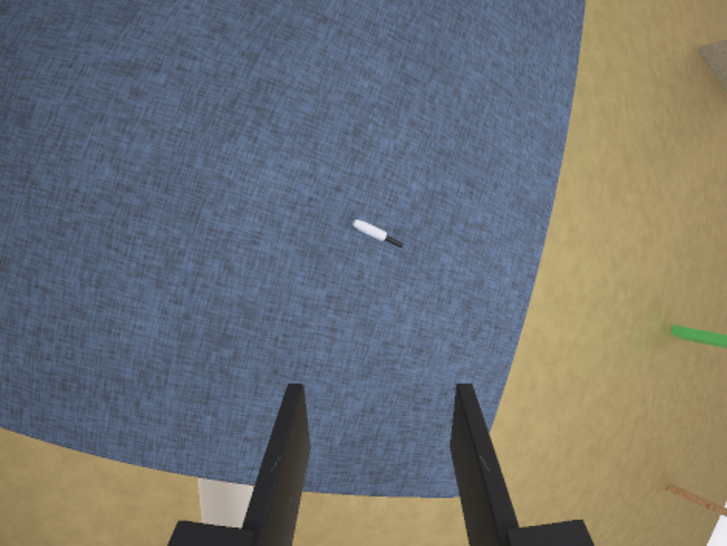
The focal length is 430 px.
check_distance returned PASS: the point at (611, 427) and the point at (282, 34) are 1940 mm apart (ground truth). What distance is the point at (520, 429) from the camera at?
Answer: The camera is 1373 mm from the point at (520, 429).
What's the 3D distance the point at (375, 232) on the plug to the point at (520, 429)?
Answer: It comes to 1303 mm.
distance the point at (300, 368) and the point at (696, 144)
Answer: I get 2463 mm.
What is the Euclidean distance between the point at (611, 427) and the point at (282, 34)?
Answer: 1940 mm
